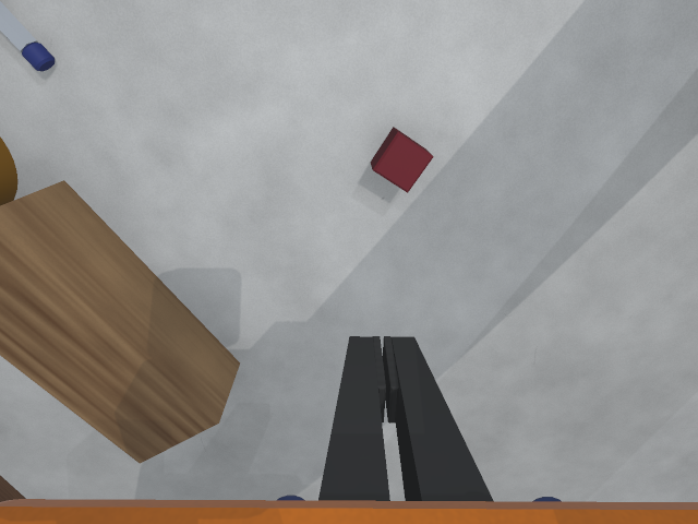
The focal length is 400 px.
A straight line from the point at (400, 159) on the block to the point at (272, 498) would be 12 inches long.
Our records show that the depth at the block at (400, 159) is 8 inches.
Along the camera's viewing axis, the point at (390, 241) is 10 inches out.
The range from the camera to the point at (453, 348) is 11 inches.
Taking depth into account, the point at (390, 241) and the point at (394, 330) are 3 inches apart.
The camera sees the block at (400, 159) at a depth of 8 inches.
